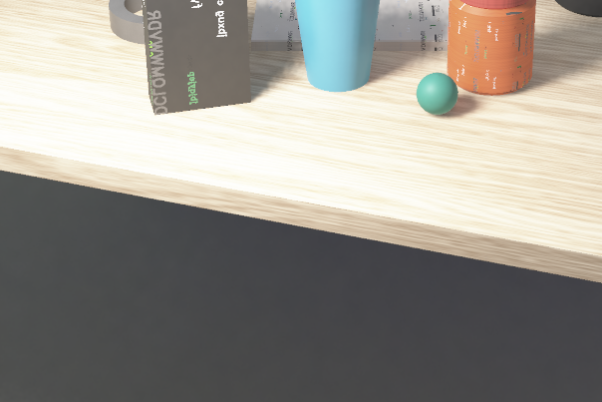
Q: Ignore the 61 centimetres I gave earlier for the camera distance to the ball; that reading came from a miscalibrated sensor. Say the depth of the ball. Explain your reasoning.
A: Actual span ~ 3.8 cm
Opposite edges: (417, 93), (457, 93)
Apparent span = 457 - 417 = 40 px
Focal length ~ 1520 px
Depth = focal length * actual span / apparent span = 1520 * 3.8 / 40 = 144.4 cm
